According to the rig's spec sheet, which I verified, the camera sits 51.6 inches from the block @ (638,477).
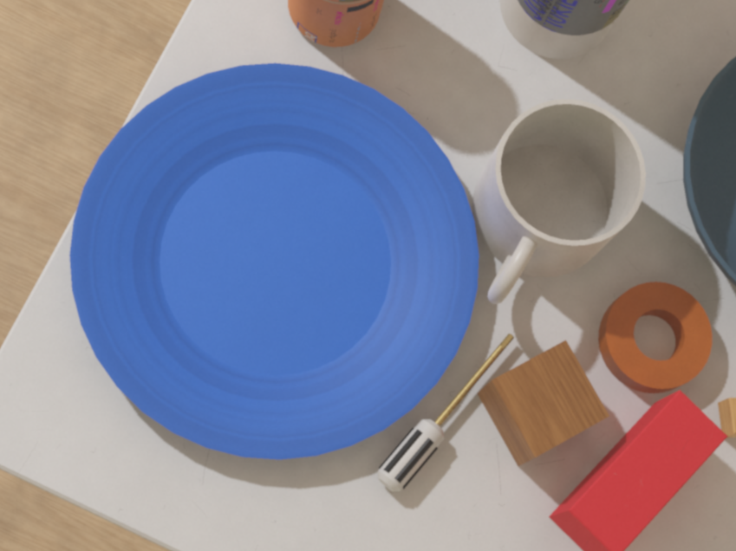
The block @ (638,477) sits 51.6 inches from the camera.
